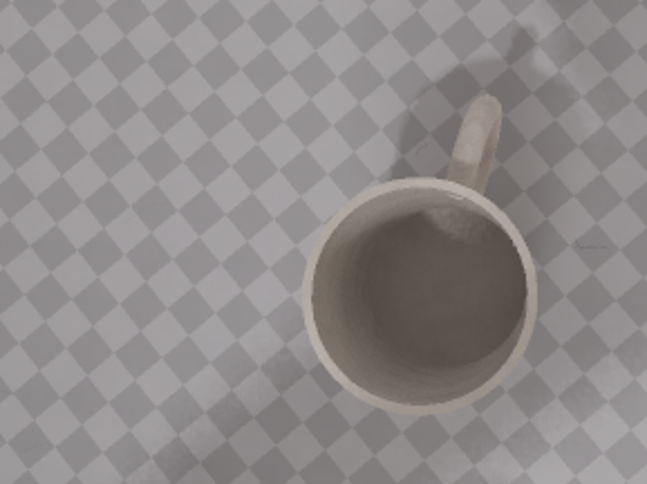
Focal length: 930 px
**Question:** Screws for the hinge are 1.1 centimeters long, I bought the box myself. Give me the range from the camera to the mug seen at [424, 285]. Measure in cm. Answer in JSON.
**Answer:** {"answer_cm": 39.4}

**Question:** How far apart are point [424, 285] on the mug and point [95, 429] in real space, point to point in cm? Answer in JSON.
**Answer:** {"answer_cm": 15.6}

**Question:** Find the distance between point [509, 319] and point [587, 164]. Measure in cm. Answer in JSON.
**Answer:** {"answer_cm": 7.4}

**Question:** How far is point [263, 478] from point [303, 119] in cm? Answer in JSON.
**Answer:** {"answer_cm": 15.4}

